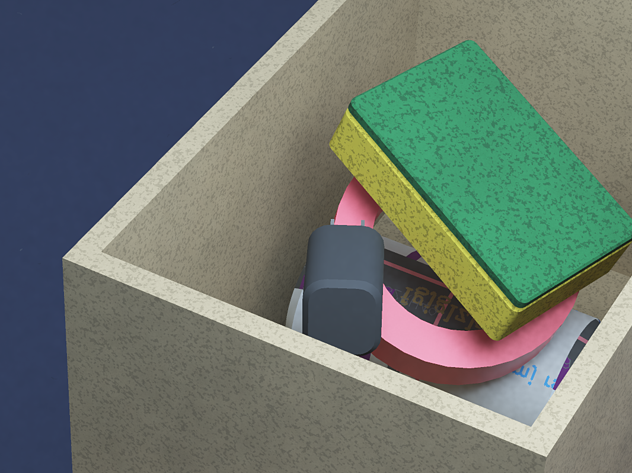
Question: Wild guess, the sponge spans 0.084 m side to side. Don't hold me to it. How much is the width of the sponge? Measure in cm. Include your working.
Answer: Depth ≈ 88.4 cm
Endpoints: (411, 243), (550, 126)
Size in pixels = sqrt((550 - 411)^2 + (243 - 126)^2) = 182 px
Focal length ≈ 2120 px
True size = depth * size in pixels / focal length = 88.4 * 182 / 2120 = 7.6 cm
